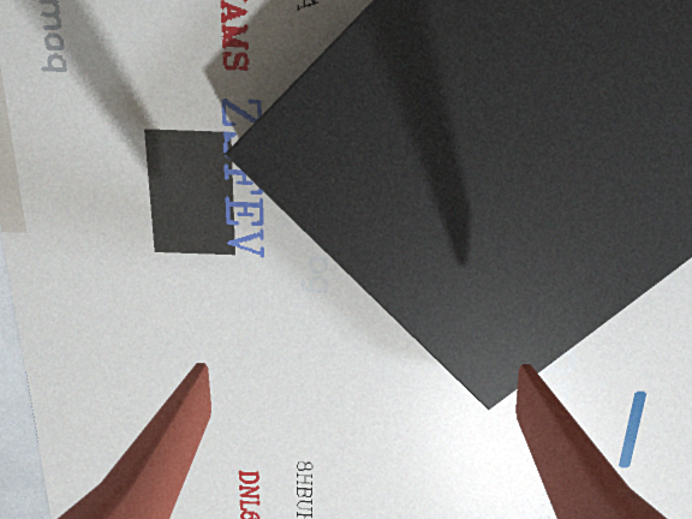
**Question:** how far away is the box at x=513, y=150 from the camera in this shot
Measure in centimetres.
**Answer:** 16.1 centimetres

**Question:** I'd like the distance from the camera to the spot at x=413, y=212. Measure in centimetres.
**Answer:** 16.8 centimetres

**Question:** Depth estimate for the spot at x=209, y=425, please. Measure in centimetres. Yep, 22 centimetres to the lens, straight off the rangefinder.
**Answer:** 22 centimetres

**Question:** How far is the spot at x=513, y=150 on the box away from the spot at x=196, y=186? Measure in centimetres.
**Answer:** 10 centimetres

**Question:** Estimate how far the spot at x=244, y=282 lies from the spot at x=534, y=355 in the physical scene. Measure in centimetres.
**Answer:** 9.8 centimetres

